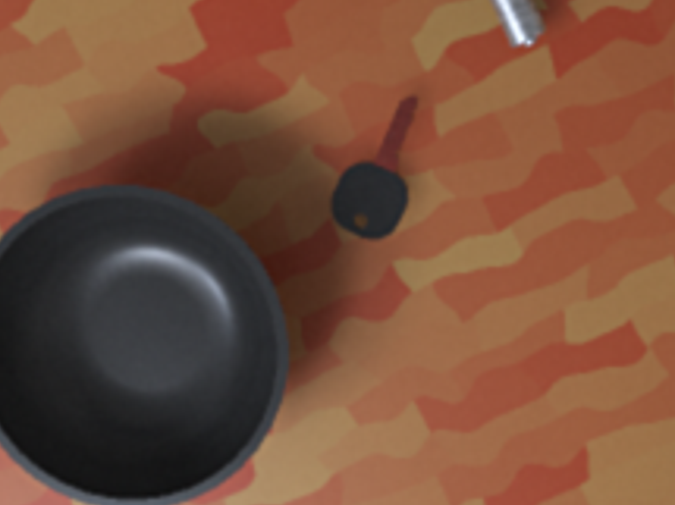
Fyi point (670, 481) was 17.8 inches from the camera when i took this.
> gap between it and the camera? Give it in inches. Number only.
17.8
